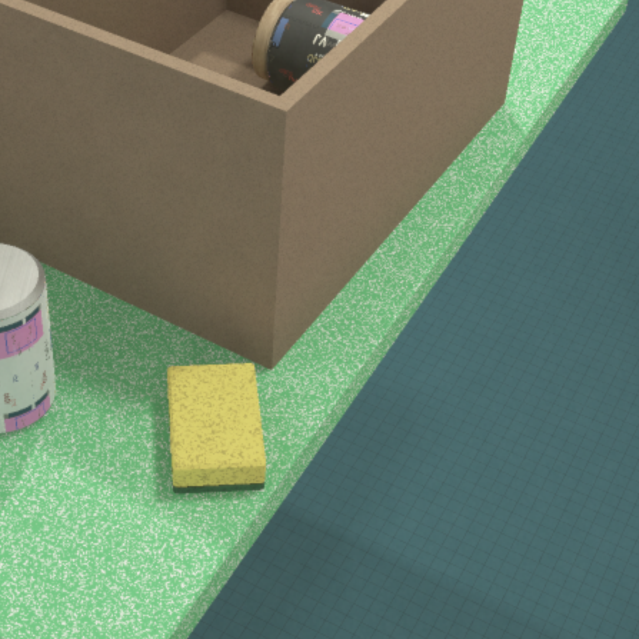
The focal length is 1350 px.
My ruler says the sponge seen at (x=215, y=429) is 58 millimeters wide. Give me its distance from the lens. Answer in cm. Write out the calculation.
Physical size ~ 5.8 cm, as given
Edge pixels: (171, 430), (261, 425)
Size in the image = sqrt((261 - 171)**2 + (430 - 425)**2) = 90 px
Depth = focal length * physical size / size in the image = 1350 * 5.8 / 90 = 87.0 cm
